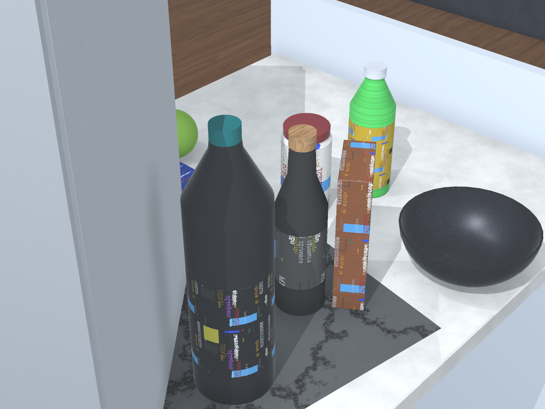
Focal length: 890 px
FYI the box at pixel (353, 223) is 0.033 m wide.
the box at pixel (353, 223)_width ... 0.033 m.
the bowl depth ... 1.009 m.
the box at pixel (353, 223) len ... 0.172 m.
